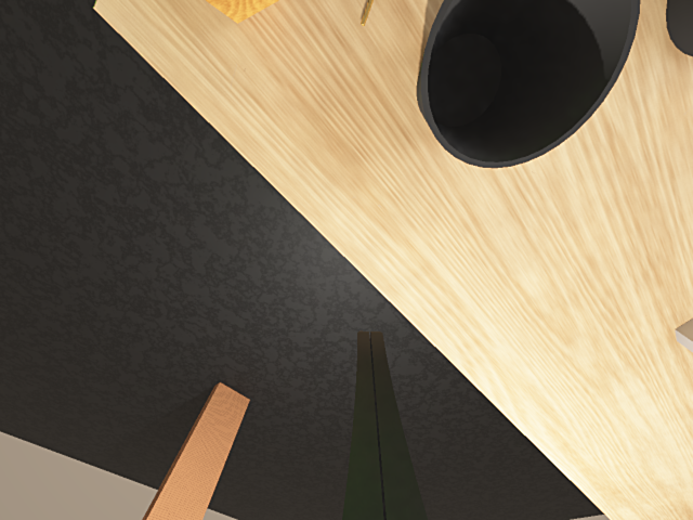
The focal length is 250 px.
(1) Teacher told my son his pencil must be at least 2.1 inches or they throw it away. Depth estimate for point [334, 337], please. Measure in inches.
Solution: 60.6 inches
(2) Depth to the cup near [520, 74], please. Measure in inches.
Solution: 6.2 inches
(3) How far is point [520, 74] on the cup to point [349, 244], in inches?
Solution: 6.9 inches
